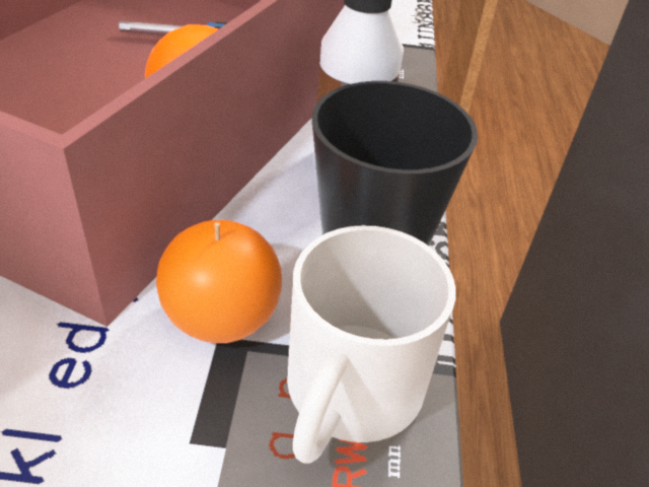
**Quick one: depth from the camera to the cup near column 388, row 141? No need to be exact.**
approximately 40 centimetres

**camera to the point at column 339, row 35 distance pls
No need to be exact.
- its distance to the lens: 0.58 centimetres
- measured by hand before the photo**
It looks closer to 41 centimetres, so I'd double-check that 0.58 centimetres.

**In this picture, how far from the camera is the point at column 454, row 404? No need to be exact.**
approximately 34 centimetres

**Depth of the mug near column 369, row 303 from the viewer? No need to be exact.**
approximately 35 centimetres

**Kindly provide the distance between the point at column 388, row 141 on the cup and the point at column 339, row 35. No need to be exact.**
approximately 7 centimetres

